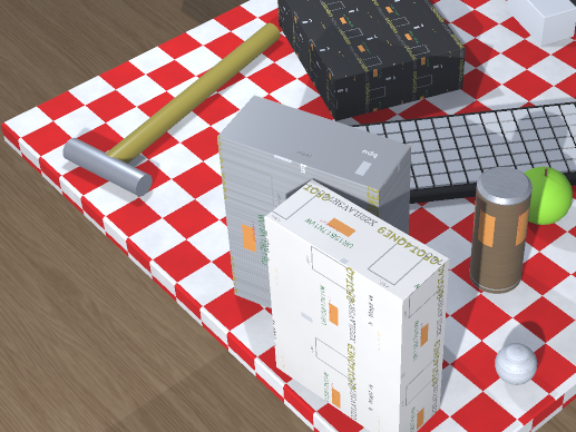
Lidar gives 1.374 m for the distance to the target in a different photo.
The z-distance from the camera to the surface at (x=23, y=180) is 2.393 m.
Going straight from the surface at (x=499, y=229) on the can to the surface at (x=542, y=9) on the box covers 0.451 m.
